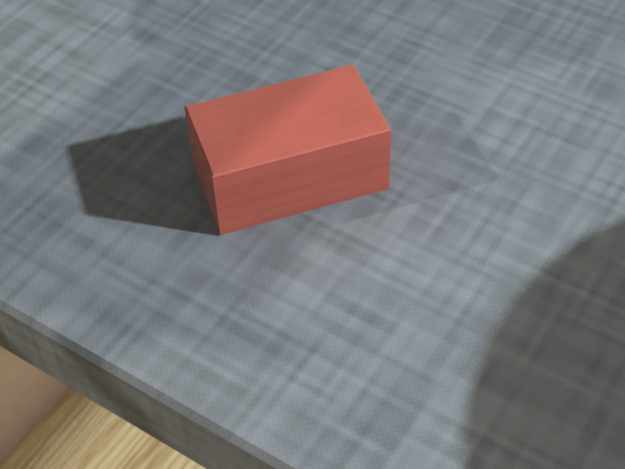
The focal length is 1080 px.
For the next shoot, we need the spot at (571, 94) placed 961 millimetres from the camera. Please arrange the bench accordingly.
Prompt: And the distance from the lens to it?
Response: 384 millimetres.

